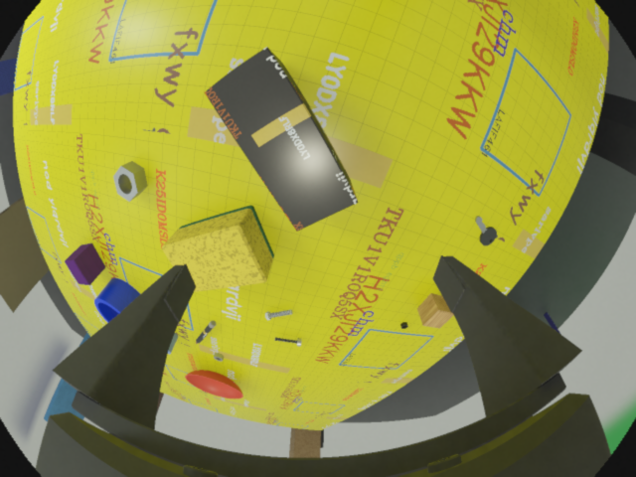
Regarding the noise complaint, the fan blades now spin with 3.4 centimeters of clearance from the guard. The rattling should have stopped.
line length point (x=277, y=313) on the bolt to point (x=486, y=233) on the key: 25 centimeters
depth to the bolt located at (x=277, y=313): 25 centimeters
